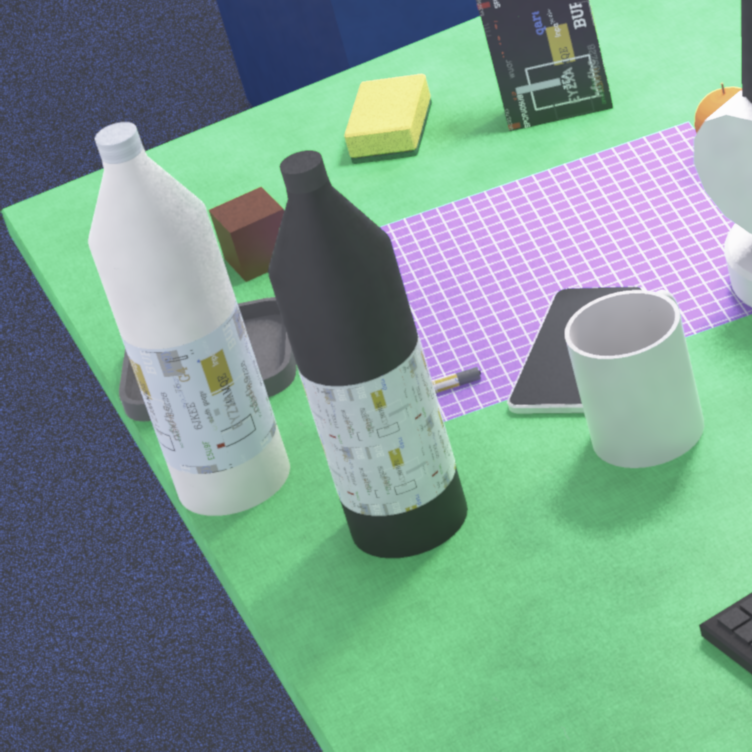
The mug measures 8 cm across.
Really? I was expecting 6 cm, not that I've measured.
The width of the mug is 8 cm.
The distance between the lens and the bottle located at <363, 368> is 202 cm.
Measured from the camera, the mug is 209 cm away.
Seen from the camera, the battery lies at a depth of 227 cm.
